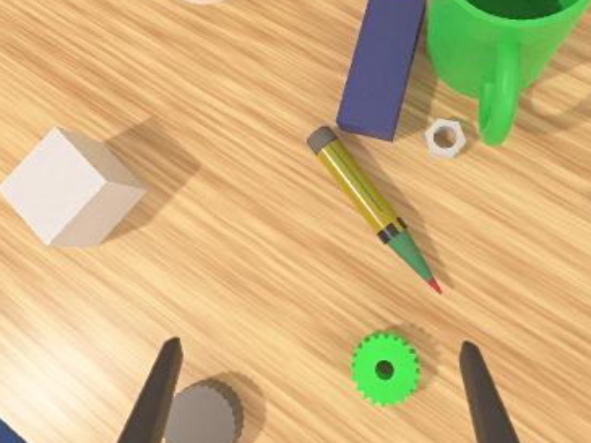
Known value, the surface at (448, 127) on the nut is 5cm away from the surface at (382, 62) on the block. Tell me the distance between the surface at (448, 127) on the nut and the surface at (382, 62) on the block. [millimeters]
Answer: 50 mm.
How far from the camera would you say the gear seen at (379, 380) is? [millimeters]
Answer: About 277 mm.
